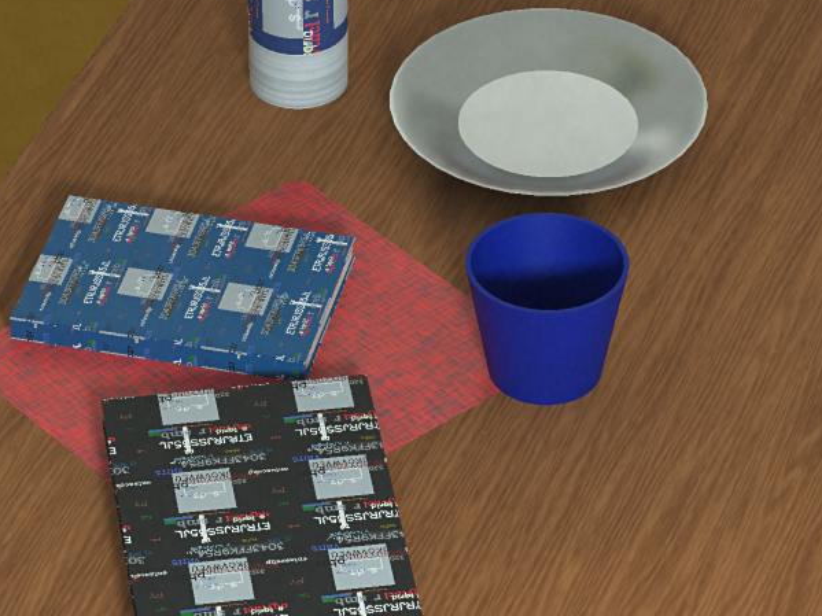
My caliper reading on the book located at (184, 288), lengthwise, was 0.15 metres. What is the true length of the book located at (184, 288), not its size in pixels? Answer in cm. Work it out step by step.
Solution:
True size = 15.0 cm (given)
Answer: 15.0 cm
